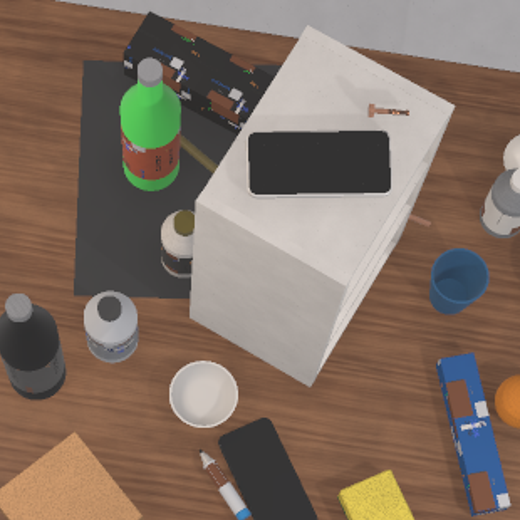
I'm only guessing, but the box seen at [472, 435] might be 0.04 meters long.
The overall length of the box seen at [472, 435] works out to 0.21 meters.
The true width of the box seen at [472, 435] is 0.05 meters.
